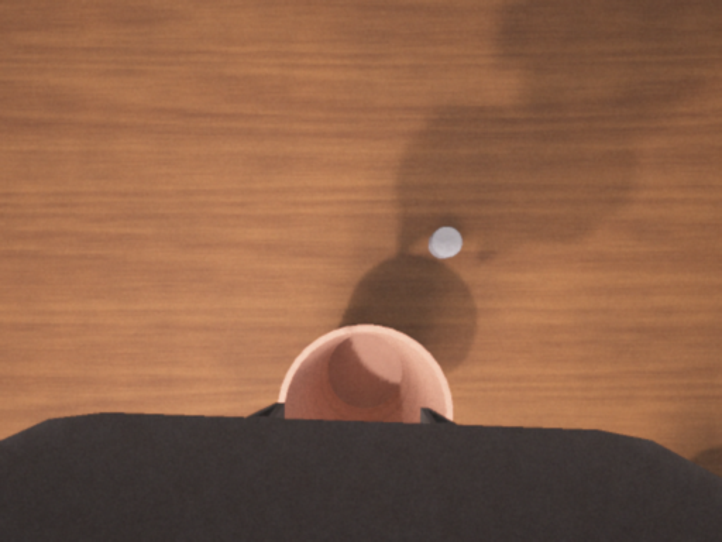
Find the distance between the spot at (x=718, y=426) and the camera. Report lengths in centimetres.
About 27.9 cm.
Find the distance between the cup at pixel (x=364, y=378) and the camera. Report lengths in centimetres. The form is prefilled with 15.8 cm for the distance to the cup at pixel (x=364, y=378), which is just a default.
About 27.8 cm.
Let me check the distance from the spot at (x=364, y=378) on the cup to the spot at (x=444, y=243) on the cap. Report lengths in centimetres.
About 11.4 cm.
